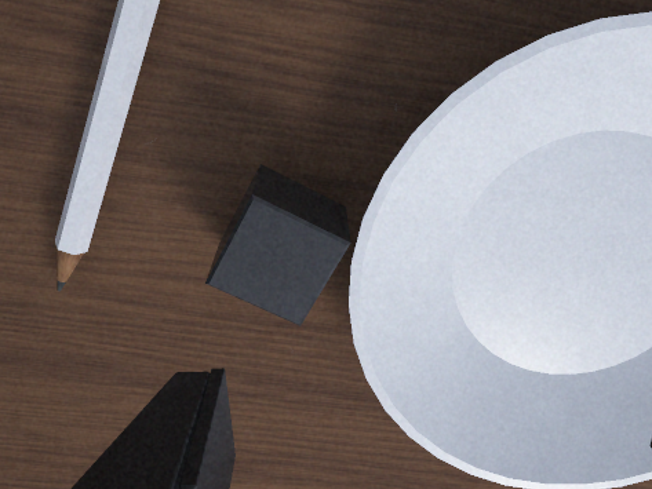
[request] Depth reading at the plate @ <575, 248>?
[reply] Approximately 18.3 cm.
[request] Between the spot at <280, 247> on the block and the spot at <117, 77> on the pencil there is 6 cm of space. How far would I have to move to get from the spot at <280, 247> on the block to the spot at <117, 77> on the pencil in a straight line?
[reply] 6 cm.
